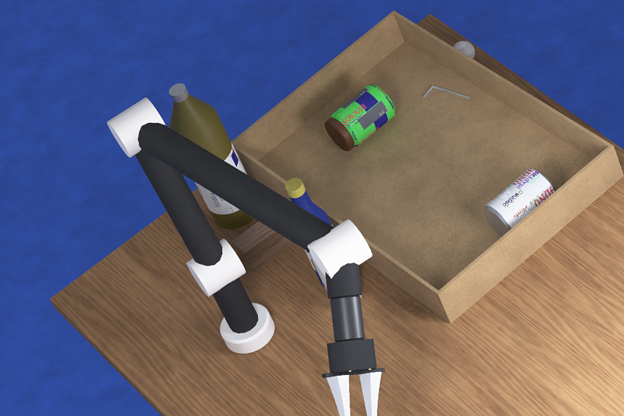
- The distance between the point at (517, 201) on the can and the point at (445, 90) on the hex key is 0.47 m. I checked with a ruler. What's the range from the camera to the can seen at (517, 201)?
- about 5.12 m
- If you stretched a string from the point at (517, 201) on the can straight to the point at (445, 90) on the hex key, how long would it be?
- 0.47 m
